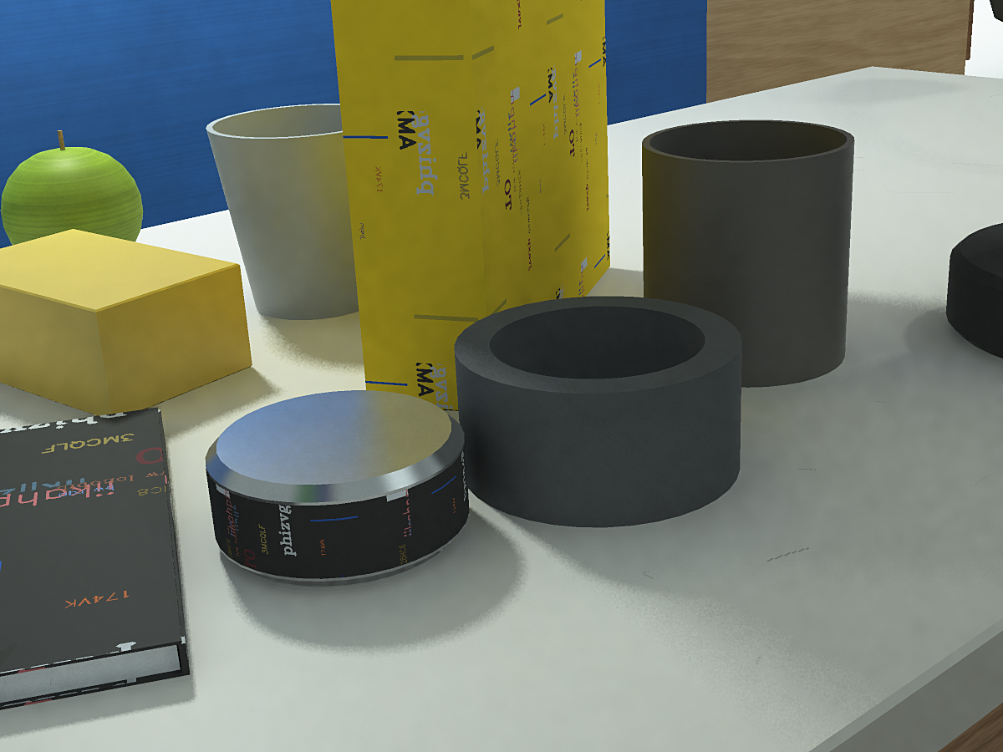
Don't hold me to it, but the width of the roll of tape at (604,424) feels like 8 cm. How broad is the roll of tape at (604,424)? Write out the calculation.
Depth: about 46.9 cm
Edges: (458, 411), (740, 411)
Size in pixels = 740 - 458 = 282 px
Focal length: about 1360 px
Actual size = depth * size in pixels / focal length = 46.9 * 282 / 1360 = 9.7 cm
